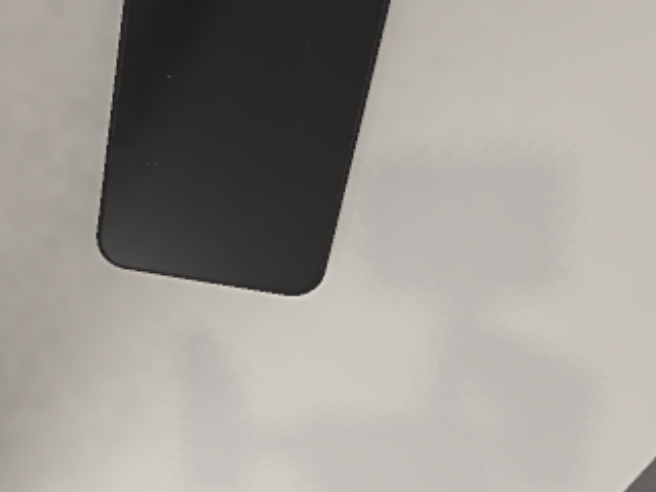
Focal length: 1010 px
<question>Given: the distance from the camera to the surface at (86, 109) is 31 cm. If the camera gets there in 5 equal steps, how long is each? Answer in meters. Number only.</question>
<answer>0.062</answer>
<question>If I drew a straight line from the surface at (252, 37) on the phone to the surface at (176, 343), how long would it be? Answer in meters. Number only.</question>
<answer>0.112</answer>
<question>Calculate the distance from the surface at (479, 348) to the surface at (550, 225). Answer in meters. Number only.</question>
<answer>0.05</answer>
